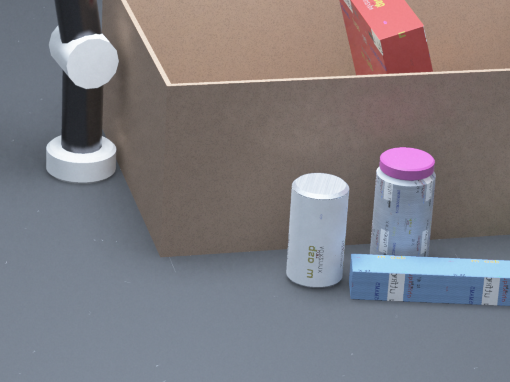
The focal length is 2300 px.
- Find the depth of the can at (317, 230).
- Around 8.7ft
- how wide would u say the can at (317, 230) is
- Around 0.2ft
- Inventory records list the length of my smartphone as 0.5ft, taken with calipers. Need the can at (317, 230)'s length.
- Around 0.4ft
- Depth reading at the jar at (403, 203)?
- Around 8.7ft
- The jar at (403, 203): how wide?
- Around 0.2ft
